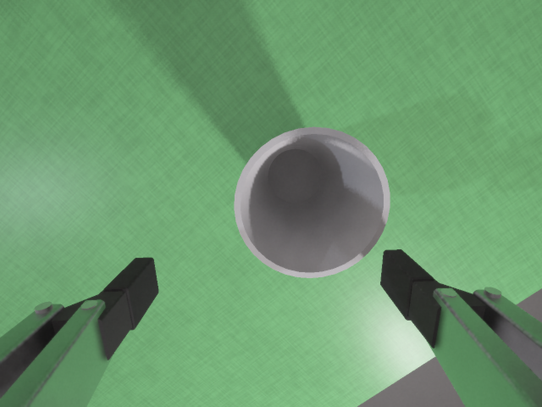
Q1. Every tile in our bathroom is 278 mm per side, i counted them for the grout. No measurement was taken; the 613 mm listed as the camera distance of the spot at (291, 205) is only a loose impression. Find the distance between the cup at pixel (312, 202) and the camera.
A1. about 220 mm

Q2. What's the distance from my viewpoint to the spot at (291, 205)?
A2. about 224 mm

